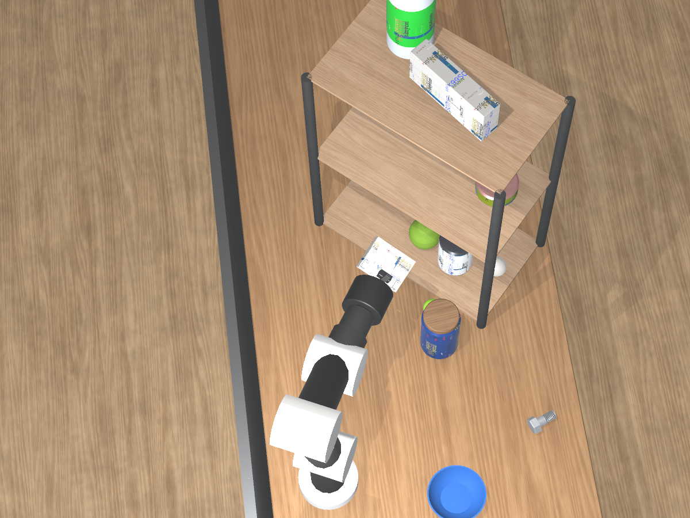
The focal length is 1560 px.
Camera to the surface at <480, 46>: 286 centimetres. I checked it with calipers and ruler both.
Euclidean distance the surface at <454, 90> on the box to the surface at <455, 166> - 11 centimetres.
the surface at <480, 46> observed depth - 286 centimetres.
